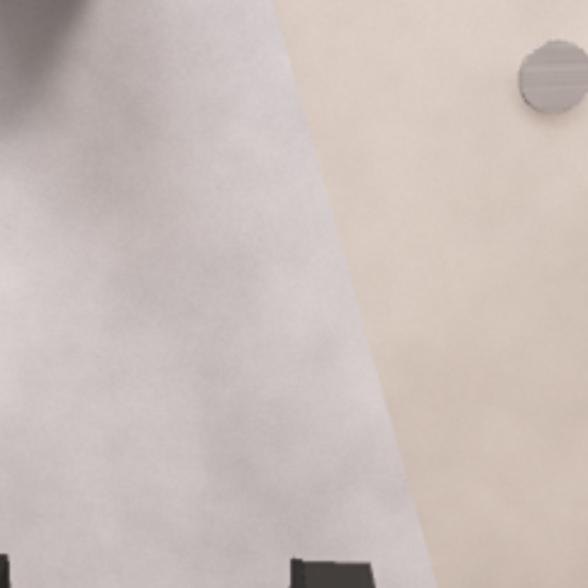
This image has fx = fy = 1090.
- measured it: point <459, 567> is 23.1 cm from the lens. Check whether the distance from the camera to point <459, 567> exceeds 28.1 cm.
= Nope
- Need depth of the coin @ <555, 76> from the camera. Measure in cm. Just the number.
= 20
